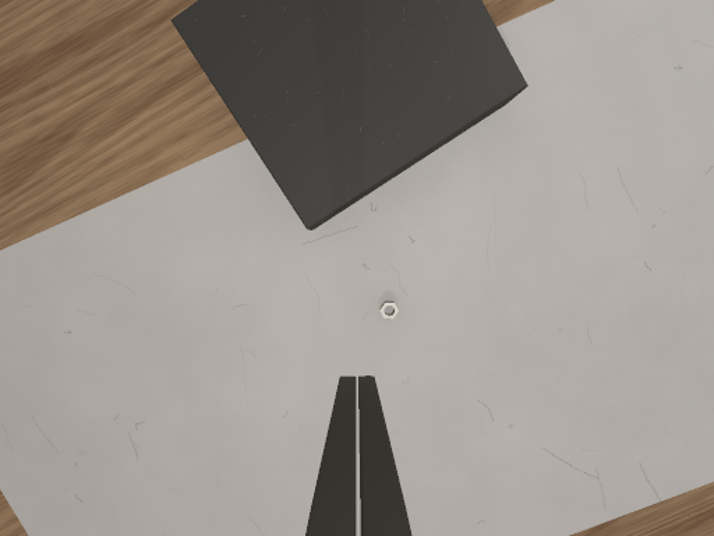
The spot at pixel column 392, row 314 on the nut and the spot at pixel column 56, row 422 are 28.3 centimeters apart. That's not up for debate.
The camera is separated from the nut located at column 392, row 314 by 24 centimeters.
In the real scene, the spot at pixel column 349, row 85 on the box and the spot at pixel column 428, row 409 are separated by 24.2 centimeters, point to point.
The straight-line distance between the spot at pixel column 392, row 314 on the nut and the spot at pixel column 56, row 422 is 28.3 centimeters.
